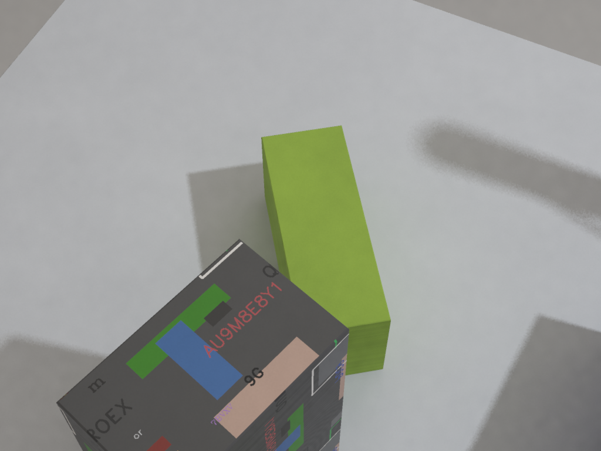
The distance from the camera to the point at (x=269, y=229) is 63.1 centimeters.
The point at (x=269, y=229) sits 63.1 centimeters from the camera.
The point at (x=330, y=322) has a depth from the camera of 41.2 centimeters.
